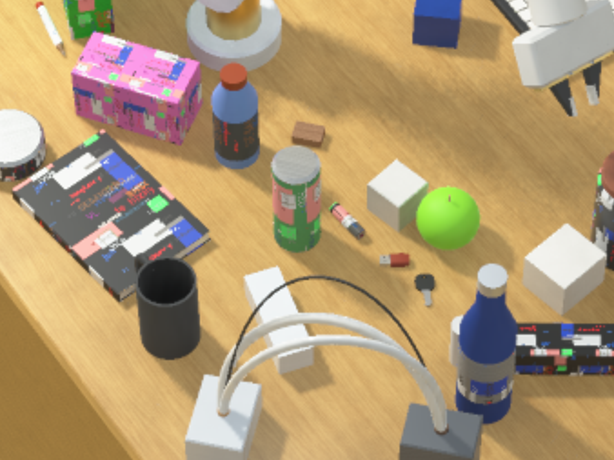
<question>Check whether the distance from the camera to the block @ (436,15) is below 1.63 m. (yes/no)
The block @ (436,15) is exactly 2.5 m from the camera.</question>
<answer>no</answer>
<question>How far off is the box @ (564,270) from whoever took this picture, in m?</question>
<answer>2.33 m</answer>
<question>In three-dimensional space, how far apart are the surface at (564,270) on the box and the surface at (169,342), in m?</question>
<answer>0.33 m</answer>
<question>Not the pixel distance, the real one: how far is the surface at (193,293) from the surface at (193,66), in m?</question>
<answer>0.26 m</answer>
